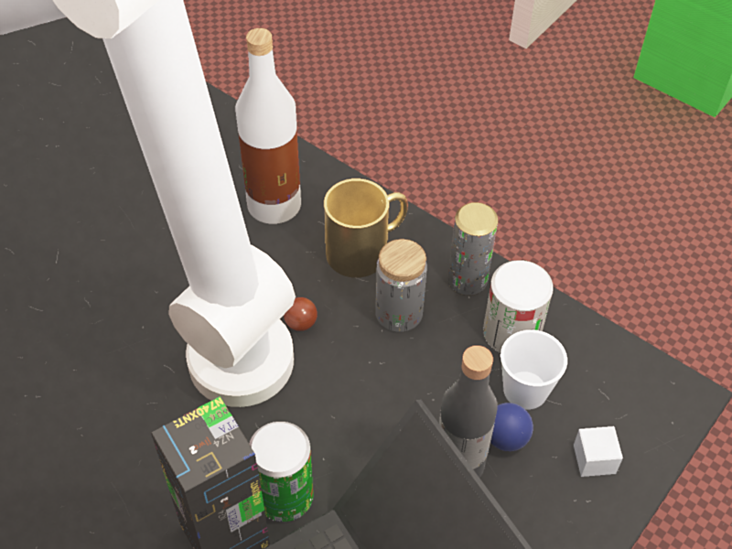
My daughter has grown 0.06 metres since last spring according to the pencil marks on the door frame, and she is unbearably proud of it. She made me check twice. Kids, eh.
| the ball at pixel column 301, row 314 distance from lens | 1.32 metres. |
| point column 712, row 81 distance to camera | 2.84 metres. |
